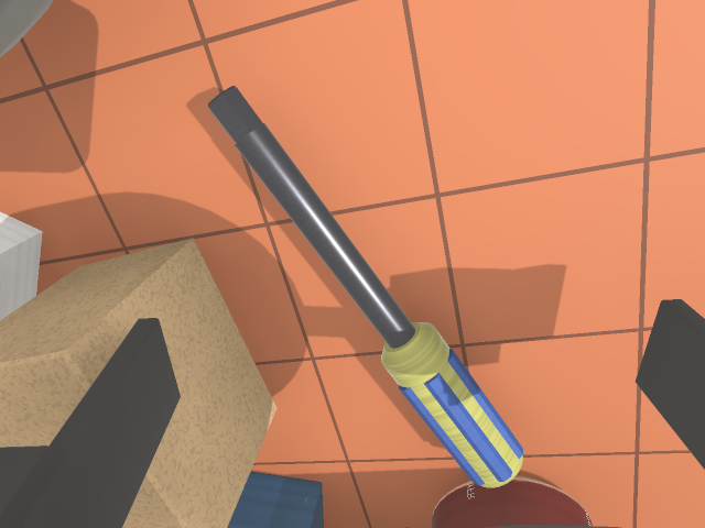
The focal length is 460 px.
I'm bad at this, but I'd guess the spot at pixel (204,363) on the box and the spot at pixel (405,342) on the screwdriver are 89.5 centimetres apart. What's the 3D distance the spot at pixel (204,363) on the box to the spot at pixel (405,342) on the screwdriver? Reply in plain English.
About 5.4 centimetres.

